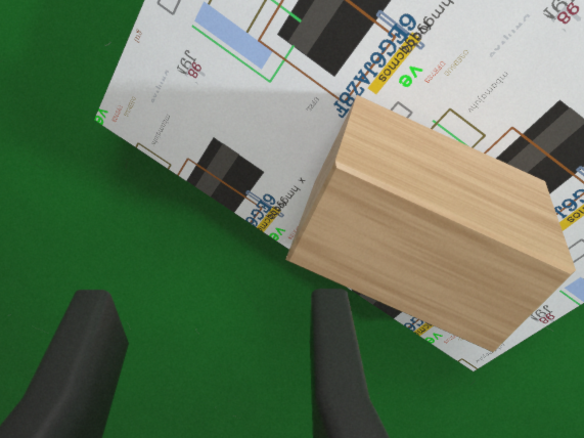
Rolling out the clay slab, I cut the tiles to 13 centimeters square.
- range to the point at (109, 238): 35 centimeters.
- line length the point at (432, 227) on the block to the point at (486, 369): 21 centimeters.
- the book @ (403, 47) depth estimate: 20 centimeters.
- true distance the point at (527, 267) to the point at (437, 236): 3 centimeters.
